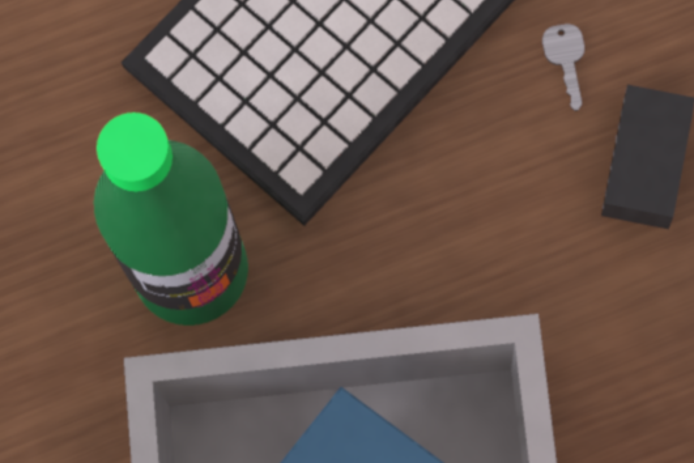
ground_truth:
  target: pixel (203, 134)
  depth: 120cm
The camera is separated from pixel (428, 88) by 120.2cm.
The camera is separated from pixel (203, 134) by 120cm.
